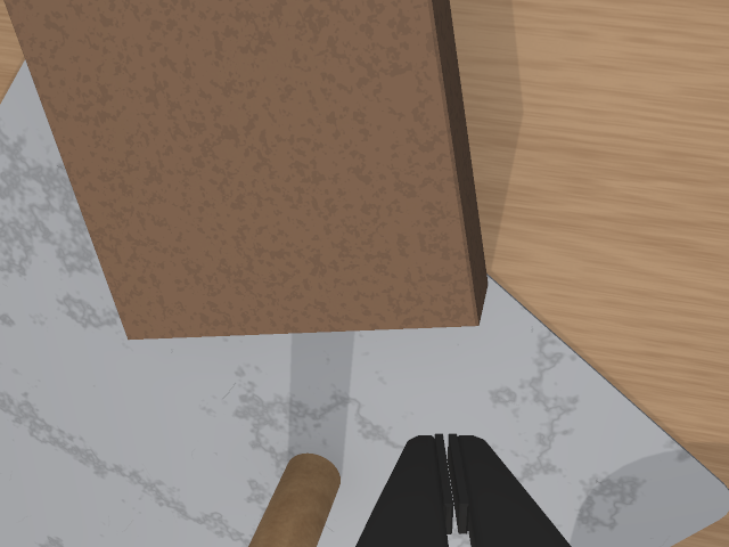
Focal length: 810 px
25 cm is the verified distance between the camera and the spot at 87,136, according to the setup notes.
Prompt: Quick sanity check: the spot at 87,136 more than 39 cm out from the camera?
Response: no

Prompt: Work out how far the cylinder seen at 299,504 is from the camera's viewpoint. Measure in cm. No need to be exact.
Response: 30

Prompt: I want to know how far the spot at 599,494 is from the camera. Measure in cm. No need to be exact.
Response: 30

